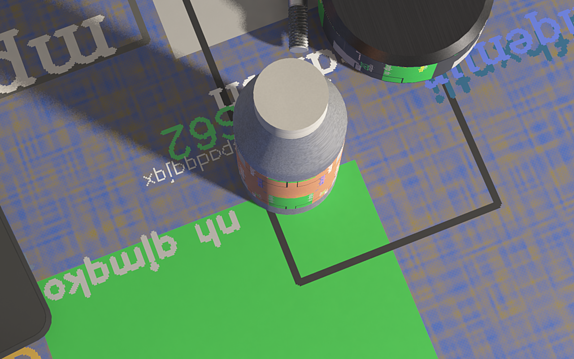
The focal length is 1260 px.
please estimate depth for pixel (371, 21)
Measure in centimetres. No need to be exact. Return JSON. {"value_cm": 60}
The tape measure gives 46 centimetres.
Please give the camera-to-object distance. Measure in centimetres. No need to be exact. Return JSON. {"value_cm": 46}
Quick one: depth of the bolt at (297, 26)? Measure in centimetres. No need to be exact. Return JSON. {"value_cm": 48}
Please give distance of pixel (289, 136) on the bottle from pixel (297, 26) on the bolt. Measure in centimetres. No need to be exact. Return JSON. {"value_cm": 10}
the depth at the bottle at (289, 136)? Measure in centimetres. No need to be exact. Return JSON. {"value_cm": 39}
